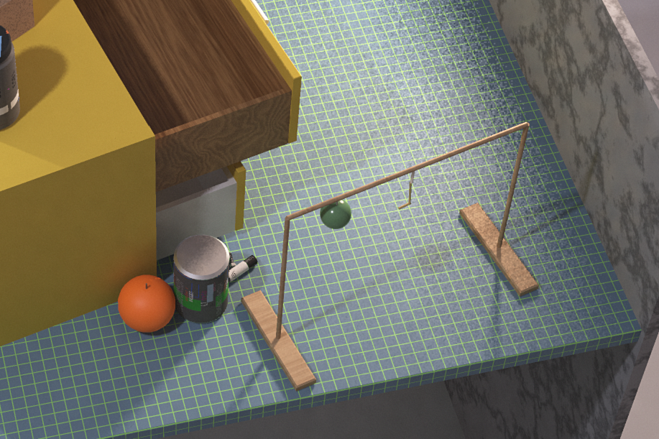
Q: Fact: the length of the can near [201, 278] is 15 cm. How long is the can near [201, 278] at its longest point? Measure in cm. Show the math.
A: True span = 15.0 cm (your figure)
Answer: 15.0 cm
